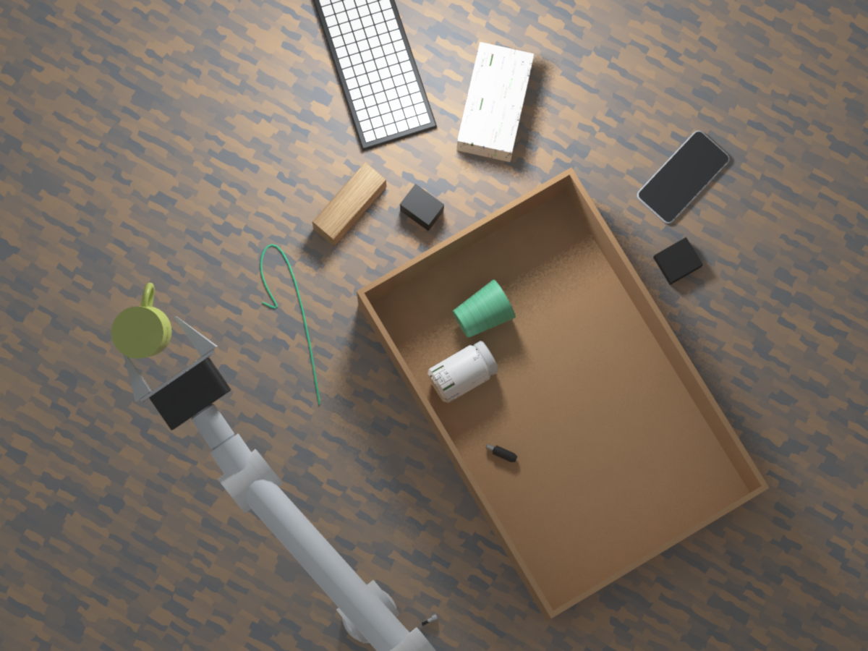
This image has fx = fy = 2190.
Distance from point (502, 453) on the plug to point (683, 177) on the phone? 0.55 m
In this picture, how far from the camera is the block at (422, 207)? 3.57 m
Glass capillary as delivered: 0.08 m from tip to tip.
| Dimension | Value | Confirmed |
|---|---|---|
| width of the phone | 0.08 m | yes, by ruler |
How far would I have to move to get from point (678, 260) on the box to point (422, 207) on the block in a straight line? 0.45 m
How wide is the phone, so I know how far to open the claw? 0.08 m
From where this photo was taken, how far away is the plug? 3.74 m
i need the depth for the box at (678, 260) 3.79 m
